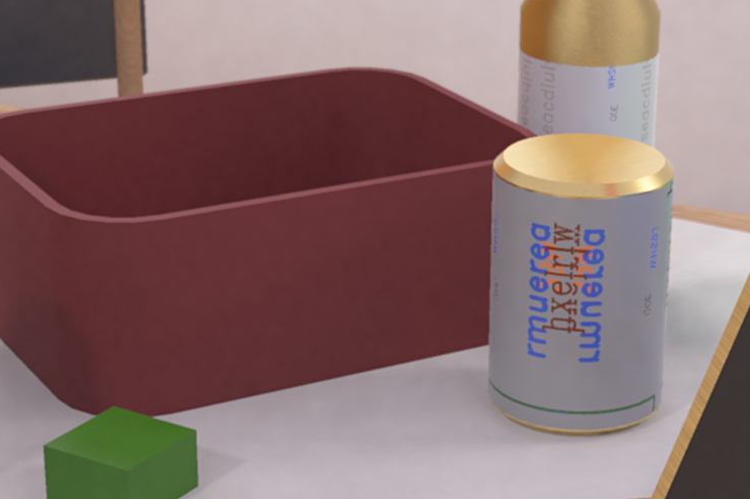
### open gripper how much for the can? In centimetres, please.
7.2 centimeters

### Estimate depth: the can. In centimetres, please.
82.4 centimeters

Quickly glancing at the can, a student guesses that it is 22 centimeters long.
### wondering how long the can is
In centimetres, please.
12.5 centimeters

